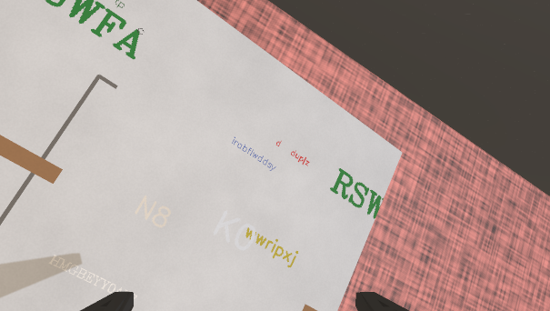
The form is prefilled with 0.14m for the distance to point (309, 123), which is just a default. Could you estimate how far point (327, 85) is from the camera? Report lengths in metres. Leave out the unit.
0.24
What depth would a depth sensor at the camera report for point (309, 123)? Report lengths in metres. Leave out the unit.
0.23
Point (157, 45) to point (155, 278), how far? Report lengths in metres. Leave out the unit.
0.11
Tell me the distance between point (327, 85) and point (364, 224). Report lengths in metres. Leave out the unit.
0.08
